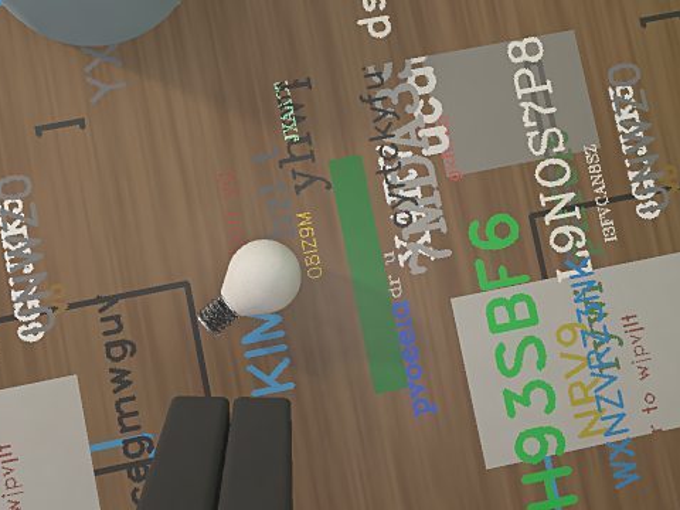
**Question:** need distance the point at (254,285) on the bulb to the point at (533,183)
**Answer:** A string stretched from the point at (254,285) on the bulb to the point at (533,183) would measure 5.7 in.

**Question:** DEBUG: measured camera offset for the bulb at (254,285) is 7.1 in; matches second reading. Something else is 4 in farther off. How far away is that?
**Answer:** That would be 11.1 in.

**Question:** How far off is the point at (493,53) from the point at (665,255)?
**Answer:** A straight line from the point at (665,255) to the point at (493,53) would be 5.2 in long.

